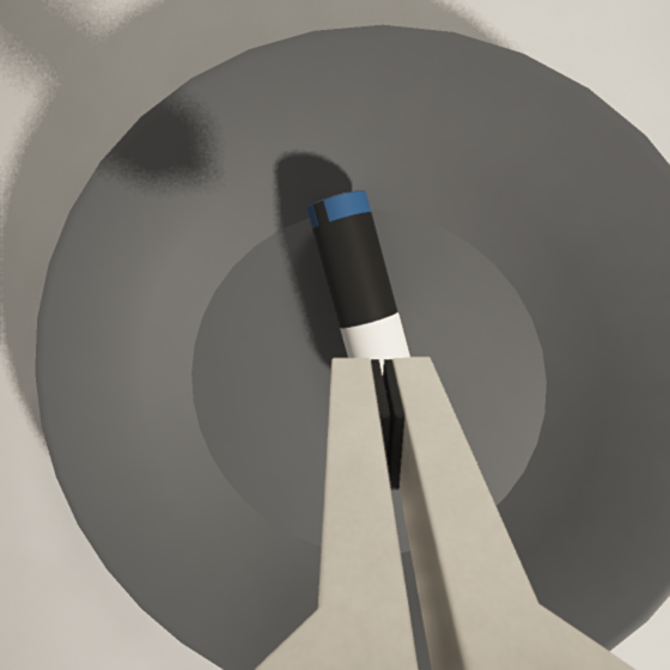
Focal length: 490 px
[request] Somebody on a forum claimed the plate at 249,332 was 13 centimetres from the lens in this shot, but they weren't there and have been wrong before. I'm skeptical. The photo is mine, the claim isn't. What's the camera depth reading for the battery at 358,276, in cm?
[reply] 13.8cm
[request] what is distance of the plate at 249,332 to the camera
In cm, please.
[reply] 16.7cm
